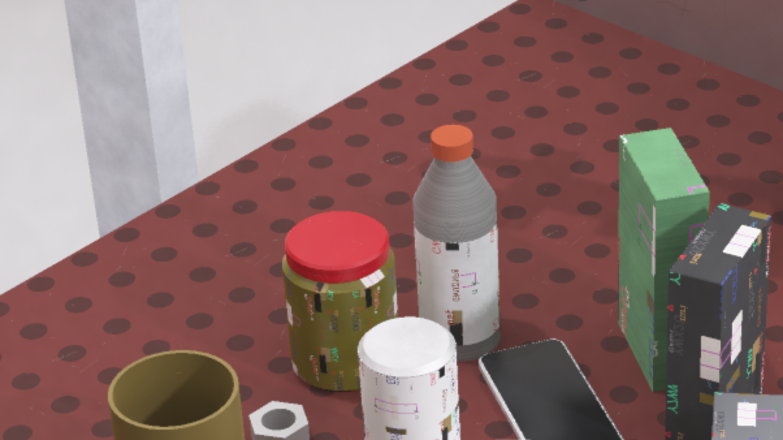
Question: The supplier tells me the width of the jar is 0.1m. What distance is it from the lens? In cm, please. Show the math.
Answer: Actual span: about 10.0 cm (from the question)
Opposite edges: (286, 304), (396, 298)
Apparent span = sqrt((396 - 286)^2 + (304 - 298)^2) = 110 px
Focal length: about 2350 px
Depth = focal length * actual span / apparent span = 2350 * 10.0 / 110 = 213.6 cm
